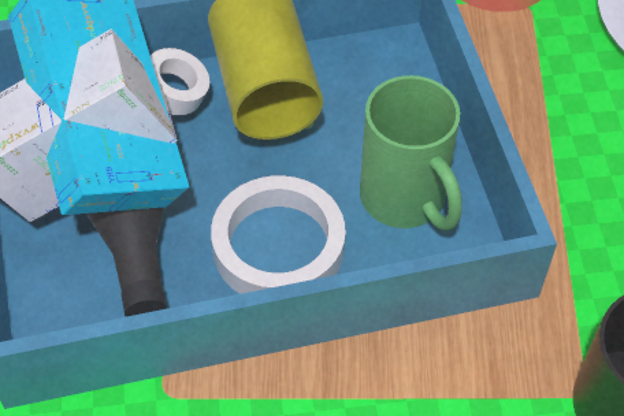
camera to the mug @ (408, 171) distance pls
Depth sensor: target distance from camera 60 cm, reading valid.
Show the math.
Depth = 60.0 cm (as stated)
There's nothing to calculate: the depth is 60.0 cm.
